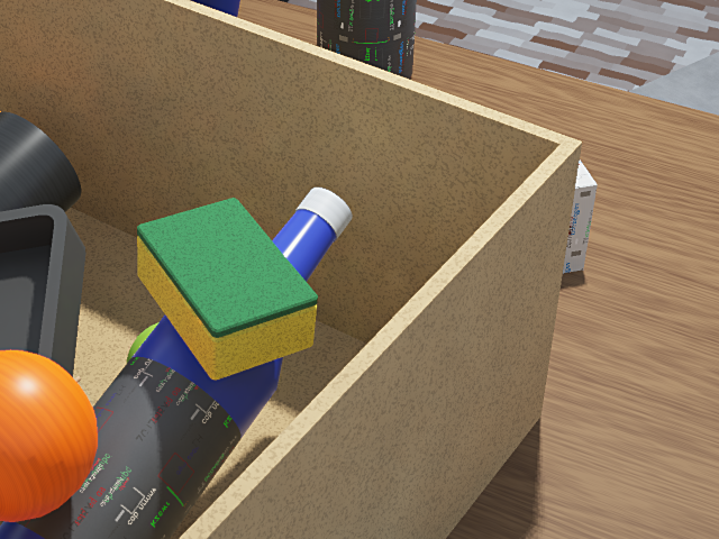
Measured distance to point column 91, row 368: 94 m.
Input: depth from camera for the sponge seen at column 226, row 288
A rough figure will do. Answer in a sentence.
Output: The sponge seen at column 226, row 288 sits about 72 centimetres away.
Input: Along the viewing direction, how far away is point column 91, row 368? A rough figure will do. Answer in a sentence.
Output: 94 m can't be right. It looks like about 94 centimetres.
